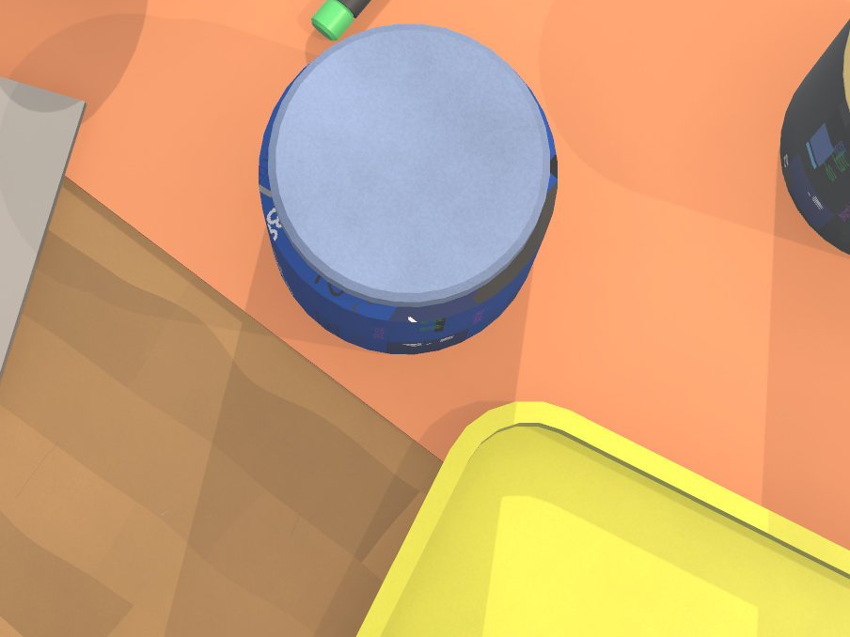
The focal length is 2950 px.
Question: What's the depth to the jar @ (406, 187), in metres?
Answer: 0.729 metres, roughly.

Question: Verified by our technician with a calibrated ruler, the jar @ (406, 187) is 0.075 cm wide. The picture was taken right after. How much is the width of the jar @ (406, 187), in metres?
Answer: Roughly 0.075 metres. The 0.075 cm figure must have the wrong number or unit.

